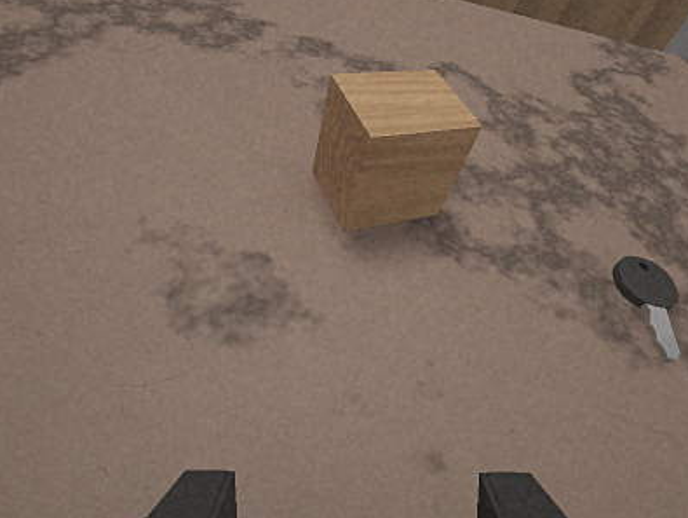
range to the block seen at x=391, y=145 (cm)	13.6
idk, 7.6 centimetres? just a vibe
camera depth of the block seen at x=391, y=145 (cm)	13.6
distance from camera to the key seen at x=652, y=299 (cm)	16.6
